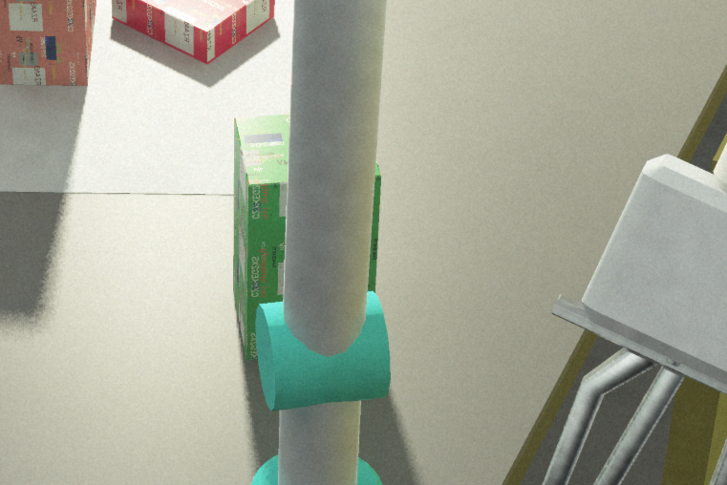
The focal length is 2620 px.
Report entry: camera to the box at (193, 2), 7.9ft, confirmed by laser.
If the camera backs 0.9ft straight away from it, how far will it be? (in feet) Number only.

8.8

